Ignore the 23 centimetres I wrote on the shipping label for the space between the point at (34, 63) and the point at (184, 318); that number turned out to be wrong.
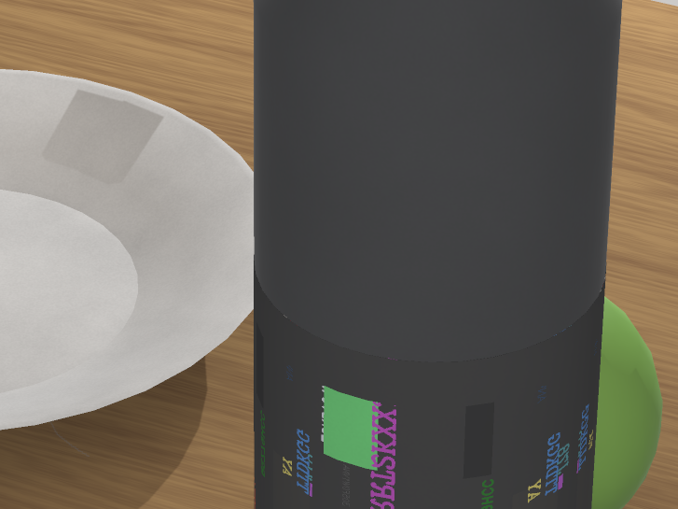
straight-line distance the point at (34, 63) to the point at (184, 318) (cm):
18.2
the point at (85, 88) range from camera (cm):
125.8
